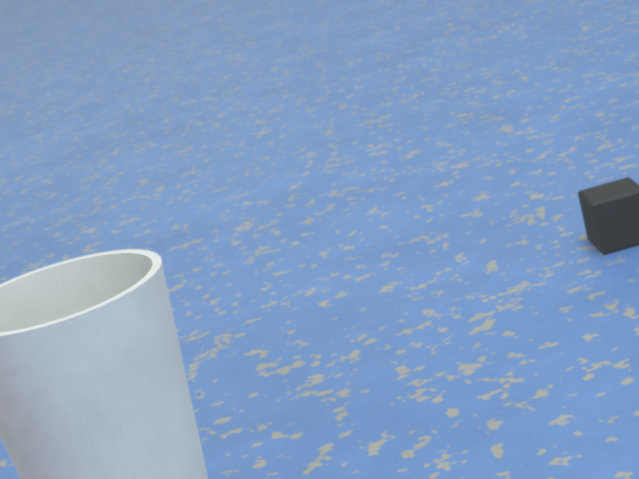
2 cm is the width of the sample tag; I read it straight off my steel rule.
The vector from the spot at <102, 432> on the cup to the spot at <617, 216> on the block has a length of 33.5 cm.
